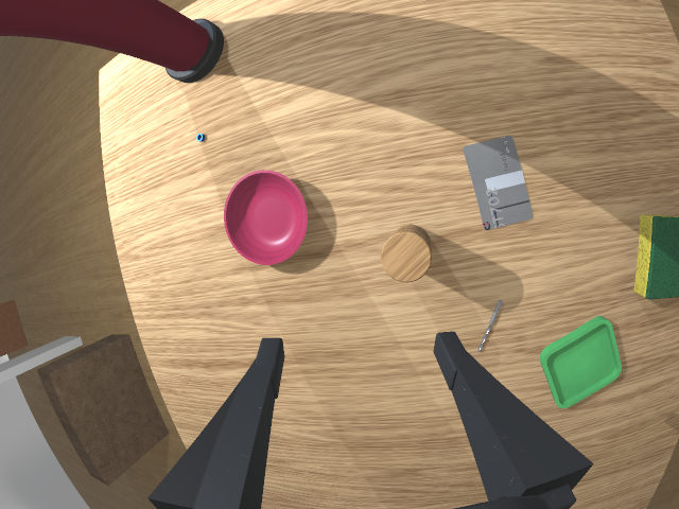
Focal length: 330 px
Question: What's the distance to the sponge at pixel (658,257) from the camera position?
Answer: about 22.5 cm

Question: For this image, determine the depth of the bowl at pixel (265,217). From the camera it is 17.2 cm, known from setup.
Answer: 17.2 cm

